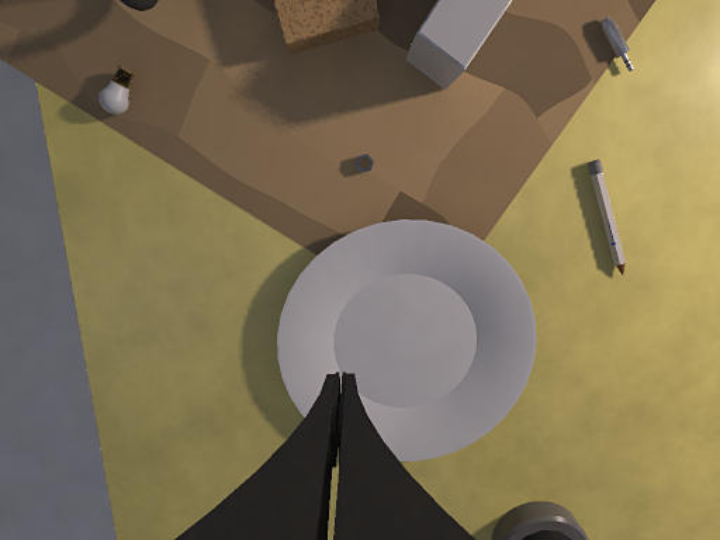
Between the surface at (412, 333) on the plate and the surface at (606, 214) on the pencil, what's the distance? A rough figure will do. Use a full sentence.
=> From the surface at (412, 333) on the plate to the surface at (606, 214) on the pencil it is 19cm.
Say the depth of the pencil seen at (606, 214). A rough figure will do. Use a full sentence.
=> Along the camera's viewing axis, the pencil seen at (606, 214) is 32cm out.
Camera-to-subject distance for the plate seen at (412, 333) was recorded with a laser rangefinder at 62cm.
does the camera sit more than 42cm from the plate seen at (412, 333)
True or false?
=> True
